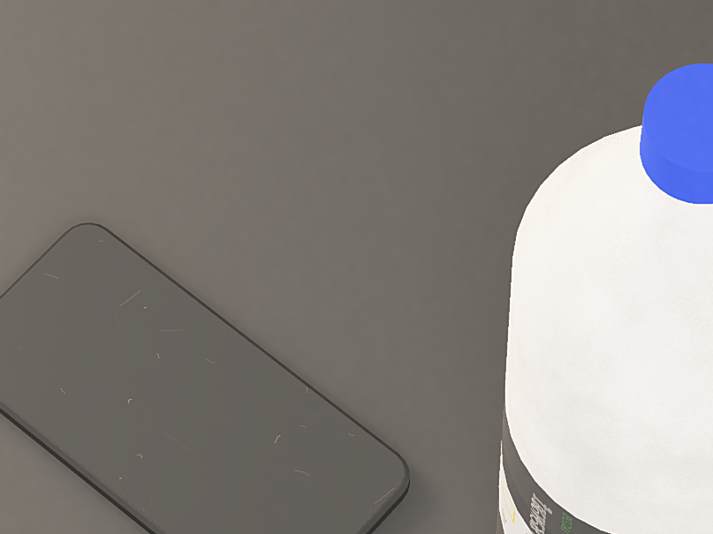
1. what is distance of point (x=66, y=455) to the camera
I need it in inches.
approx. 42.8 inches
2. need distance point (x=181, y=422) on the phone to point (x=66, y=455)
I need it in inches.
approx. 1.5 inches
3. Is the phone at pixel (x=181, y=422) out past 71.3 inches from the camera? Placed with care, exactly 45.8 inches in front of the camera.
nope
